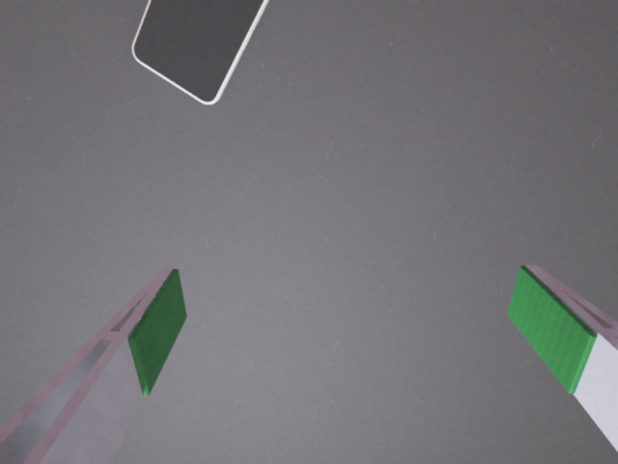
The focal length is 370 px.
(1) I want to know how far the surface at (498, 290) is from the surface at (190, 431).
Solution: roughly 42.1 cm
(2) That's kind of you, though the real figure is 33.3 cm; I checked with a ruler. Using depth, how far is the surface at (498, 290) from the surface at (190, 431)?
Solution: 33.3 cm
